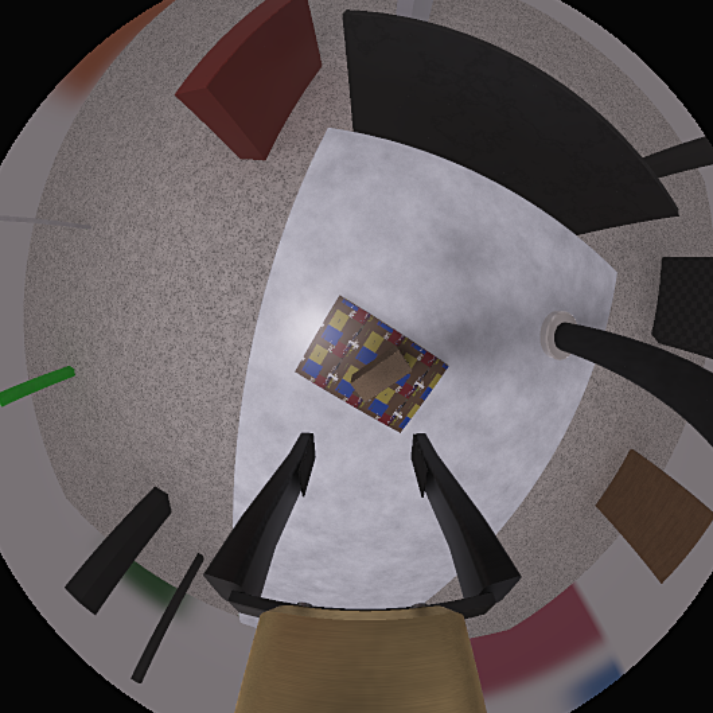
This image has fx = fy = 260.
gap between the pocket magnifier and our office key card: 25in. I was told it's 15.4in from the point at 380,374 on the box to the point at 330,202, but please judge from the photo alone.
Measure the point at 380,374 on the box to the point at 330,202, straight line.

around 10.7in

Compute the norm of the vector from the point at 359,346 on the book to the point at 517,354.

around 10.7in

